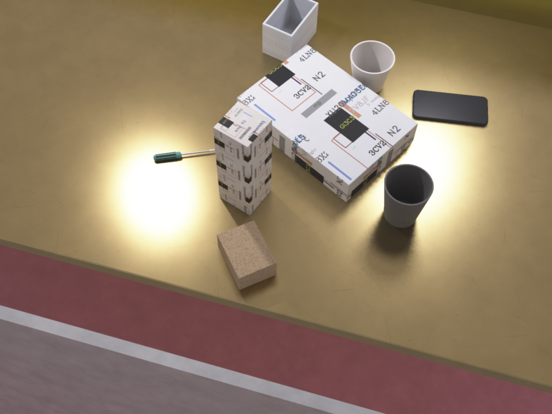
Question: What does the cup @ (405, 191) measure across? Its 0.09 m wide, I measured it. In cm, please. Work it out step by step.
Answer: Real size = 9.0 cm (given)
There's nothing to calculate: the width is 9.0 cm.
